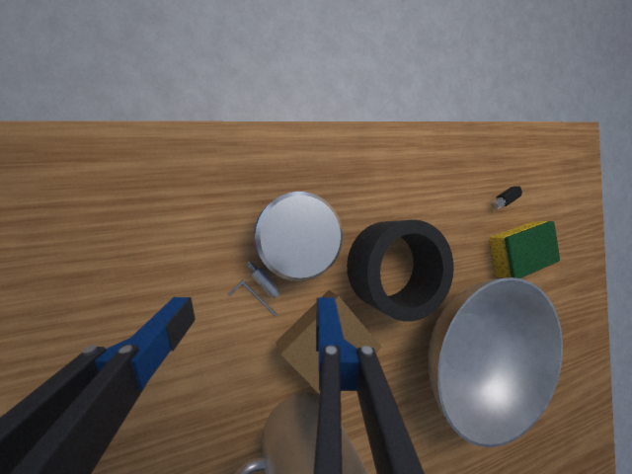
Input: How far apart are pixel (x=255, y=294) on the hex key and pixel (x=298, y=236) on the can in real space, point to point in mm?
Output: approx 77 mm
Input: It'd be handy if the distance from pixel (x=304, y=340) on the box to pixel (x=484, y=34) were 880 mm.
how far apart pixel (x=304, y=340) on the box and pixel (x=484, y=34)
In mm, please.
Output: Roughly 1634 mm.
